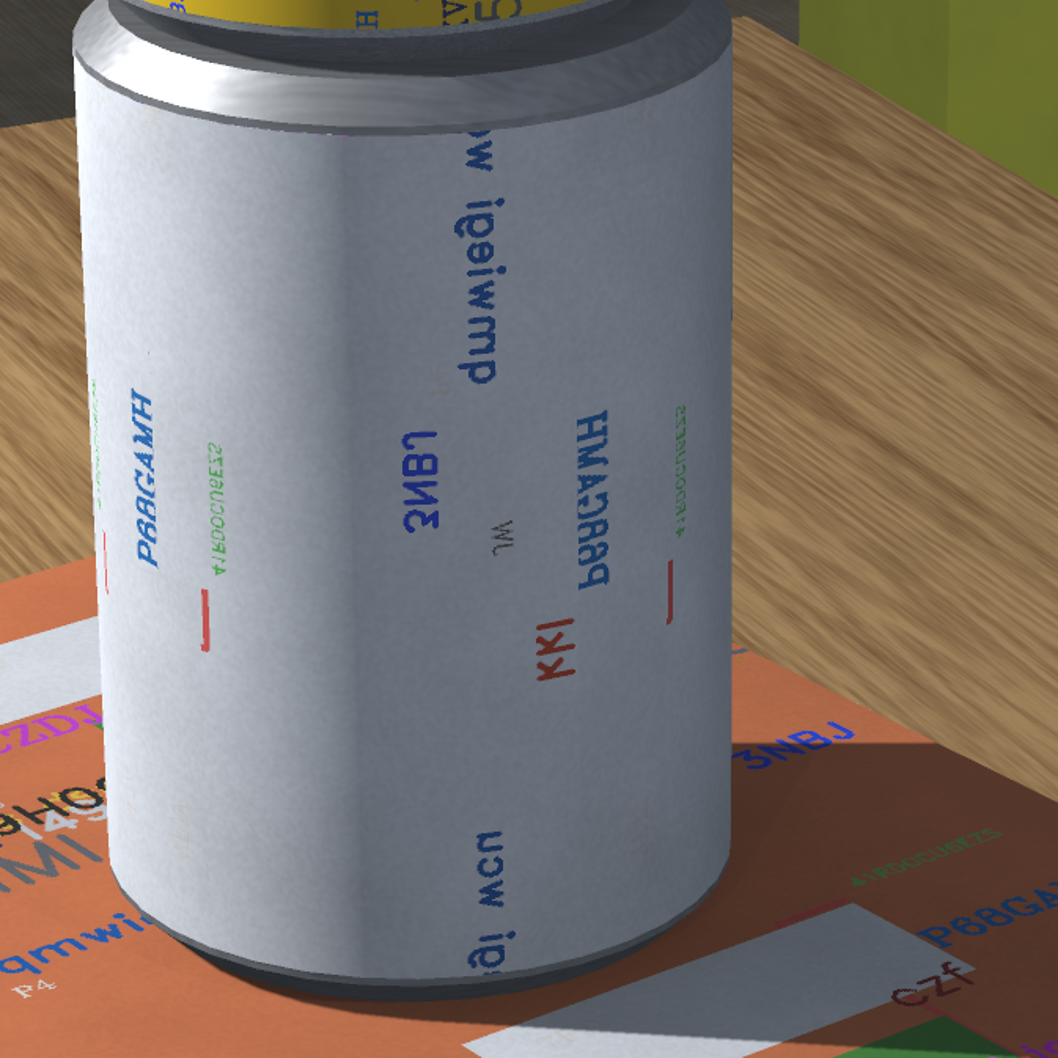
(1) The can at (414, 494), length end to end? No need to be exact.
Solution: 11 cm
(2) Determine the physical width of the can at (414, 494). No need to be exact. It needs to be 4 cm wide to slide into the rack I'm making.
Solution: 7 cm
